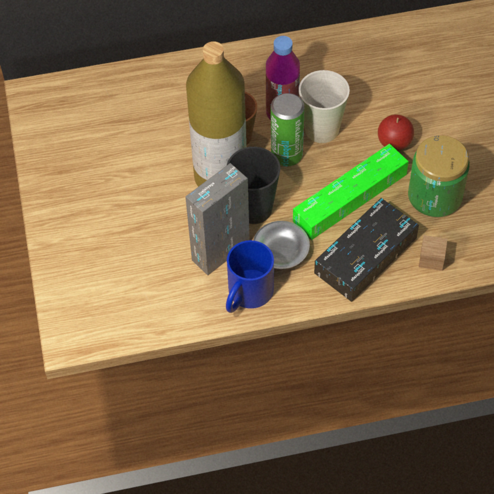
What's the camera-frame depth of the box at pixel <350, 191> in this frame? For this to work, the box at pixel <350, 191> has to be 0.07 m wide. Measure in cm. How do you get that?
Actual size ≈ 5.8 cm
Edge pixels: (340, 176), (360, 206)
Size in pixels = √((360 - 340)² + (206 - 176)²) = 36 px
Focal length ≈ 1270 px
Distance = focal length × actual size / size in pixels = 1270 × 5.8 / 36 = 204.6 cm
